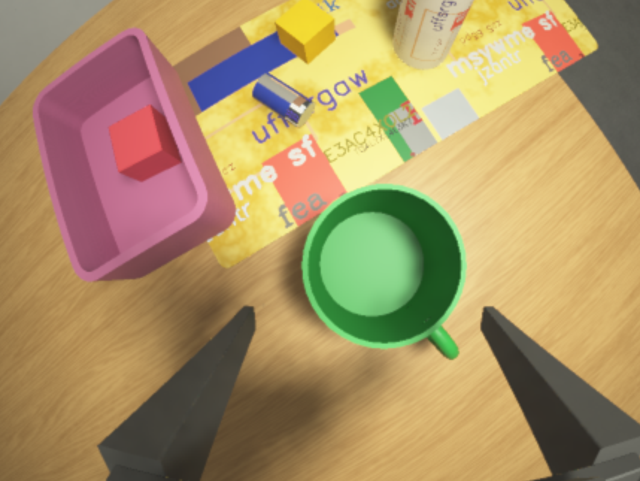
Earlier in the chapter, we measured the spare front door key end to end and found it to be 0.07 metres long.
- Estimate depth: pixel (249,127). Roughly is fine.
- Approximately 0.33 metres
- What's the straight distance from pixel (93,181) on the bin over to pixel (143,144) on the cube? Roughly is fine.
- Approximately 0.09 metres
